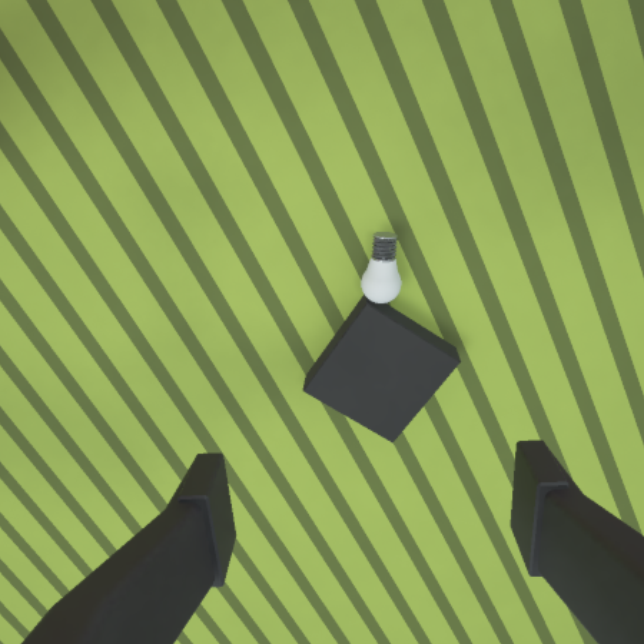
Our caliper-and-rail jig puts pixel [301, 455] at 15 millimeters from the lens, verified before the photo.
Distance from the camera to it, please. 15 millimeters can't be right. It looks like about 360 millimeters.
